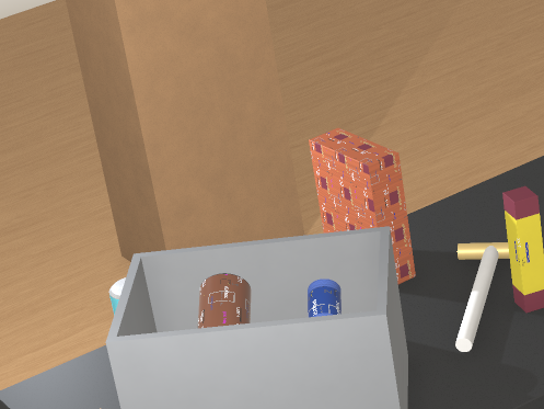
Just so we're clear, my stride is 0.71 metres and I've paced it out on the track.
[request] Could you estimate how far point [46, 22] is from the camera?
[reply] 6.92 metres.
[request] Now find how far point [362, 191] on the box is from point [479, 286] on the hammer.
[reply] 0.24 metres.
